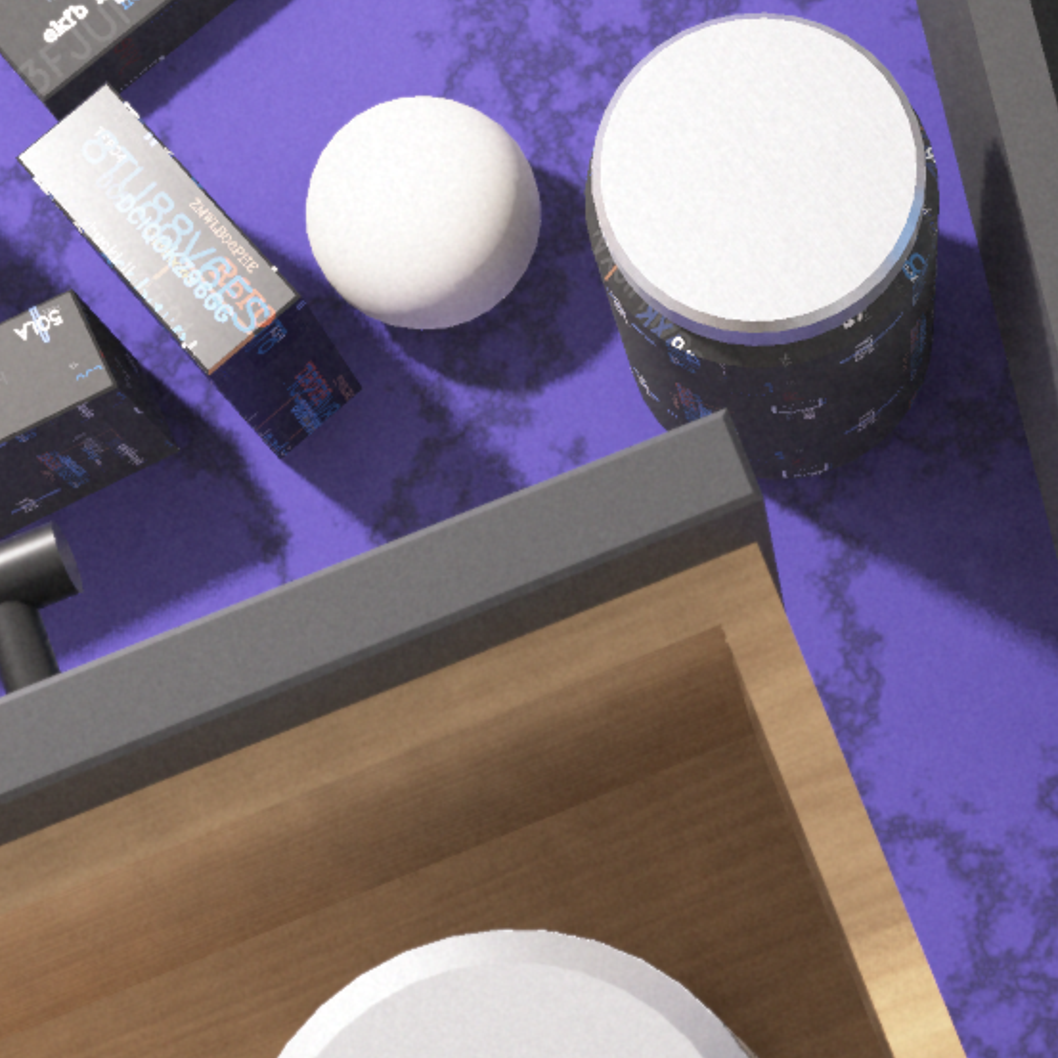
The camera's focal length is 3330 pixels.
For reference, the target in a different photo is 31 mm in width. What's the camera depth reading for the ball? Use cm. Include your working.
Actual span ≈ 5.4 cm
Edges: (311, 190), (536, 235)
Span in pixels = √((536 − 311)² + (235 − 190)²) = 229 px
Depth = focal length × actual span / span in pixels = 3330 × 5.4 / 229 = 78.5 cm
